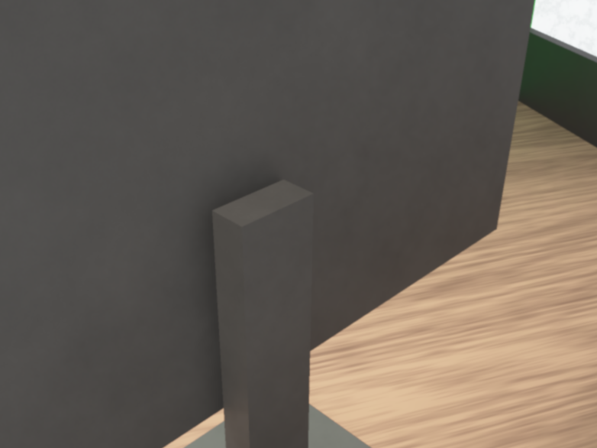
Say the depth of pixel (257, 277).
about 415mm
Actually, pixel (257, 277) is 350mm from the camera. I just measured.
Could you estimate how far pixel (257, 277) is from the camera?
350mm
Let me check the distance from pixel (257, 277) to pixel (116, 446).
about 108mm
